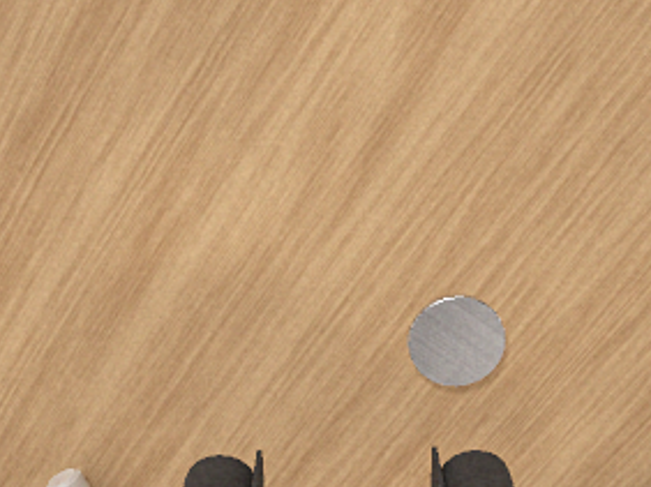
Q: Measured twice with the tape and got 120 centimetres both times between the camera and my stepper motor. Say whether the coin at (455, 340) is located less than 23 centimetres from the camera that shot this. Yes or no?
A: Yes
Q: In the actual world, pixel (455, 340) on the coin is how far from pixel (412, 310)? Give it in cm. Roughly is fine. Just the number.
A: 1
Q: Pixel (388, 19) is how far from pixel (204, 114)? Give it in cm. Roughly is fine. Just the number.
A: 4
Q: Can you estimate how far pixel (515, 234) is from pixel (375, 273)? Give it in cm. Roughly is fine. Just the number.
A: 3
